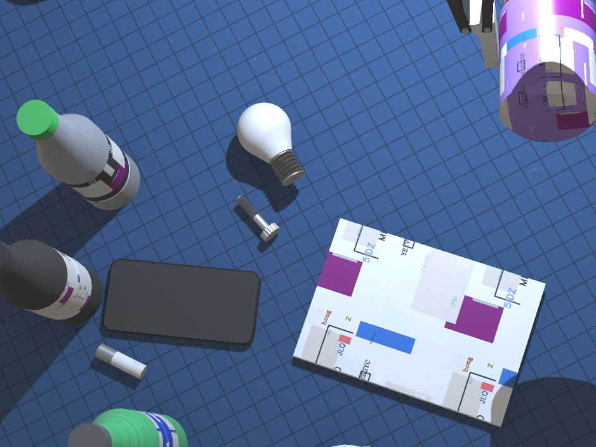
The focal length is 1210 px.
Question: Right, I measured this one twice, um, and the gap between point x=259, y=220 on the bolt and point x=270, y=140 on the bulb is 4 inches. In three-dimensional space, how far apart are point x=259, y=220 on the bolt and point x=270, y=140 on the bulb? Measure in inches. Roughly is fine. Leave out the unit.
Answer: 4

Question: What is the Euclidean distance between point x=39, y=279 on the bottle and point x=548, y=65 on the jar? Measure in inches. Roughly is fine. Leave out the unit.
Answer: 24

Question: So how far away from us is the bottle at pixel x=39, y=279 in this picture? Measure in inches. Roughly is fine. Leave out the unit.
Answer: 52

